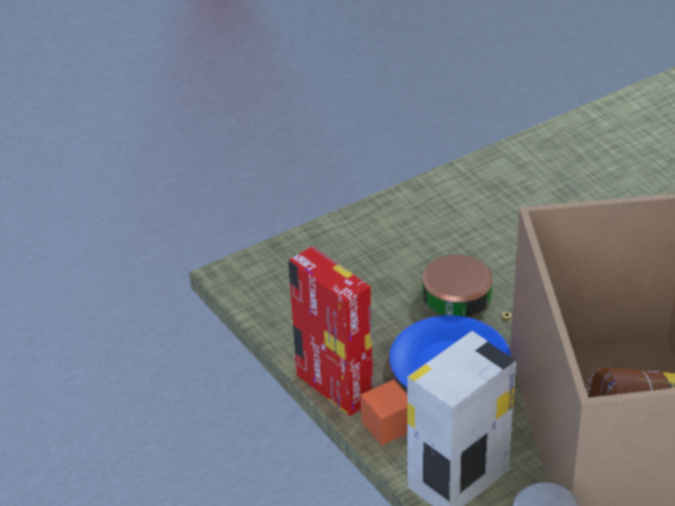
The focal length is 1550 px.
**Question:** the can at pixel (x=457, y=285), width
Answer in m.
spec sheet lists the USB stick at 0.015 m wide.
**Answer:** ~0.08 m

